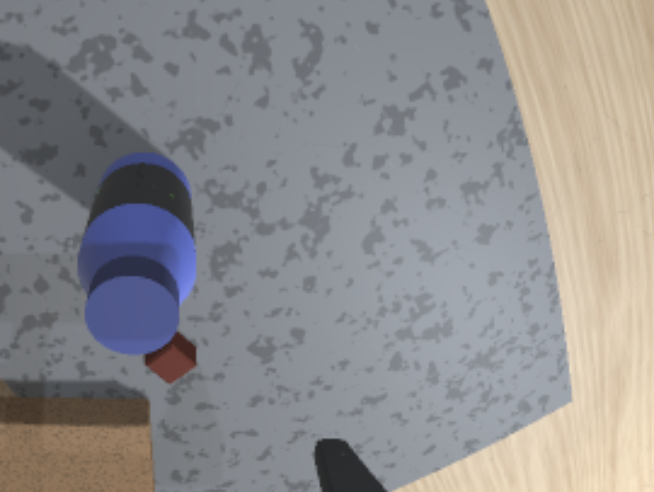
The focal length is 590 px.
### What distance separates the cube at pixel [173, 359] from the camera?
approximately 28.3 centimetres

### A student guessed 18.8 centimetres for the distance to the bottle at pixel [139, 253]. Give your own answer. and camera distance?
approximately 18.3 centimetres

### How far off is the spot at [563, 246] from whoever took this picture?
approximately 33.4 centimetres

